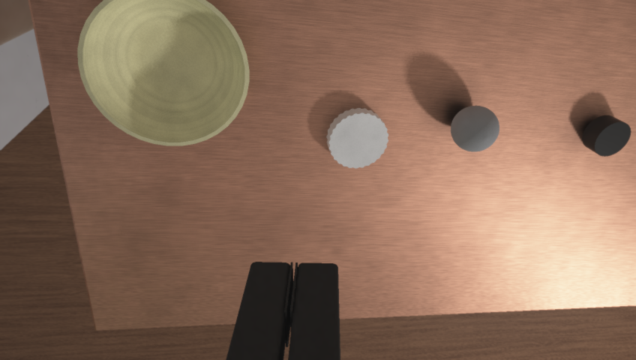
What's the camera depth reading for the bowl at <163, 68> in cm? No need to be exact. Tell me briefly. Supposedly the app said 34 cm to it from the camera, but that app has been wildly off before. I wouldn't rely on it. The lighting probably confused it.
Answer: About 32 cm.
